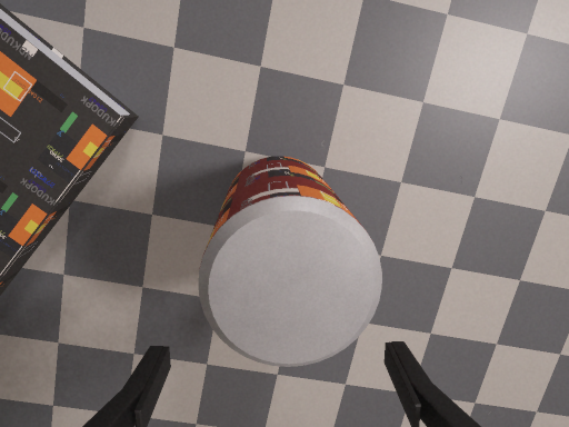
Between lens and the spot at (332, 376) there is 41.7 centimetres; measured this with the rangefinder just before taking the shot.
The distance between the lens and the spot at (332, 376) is 41.7 centimetres.
